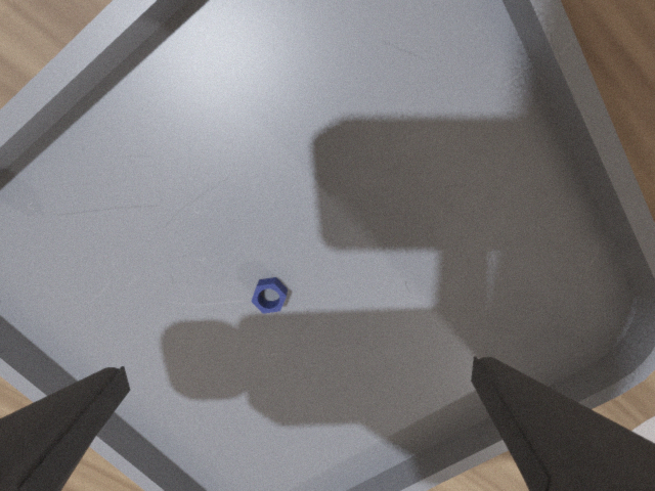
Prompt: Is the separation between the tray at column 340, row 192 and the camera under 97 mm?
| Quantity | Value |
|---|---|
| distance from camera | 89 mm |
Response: yes

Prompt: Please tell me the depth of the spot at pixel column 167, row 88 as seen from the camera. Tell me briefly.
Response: The z-distance from the camera to the spot at pixel column 167, row 88 is 81 mm.

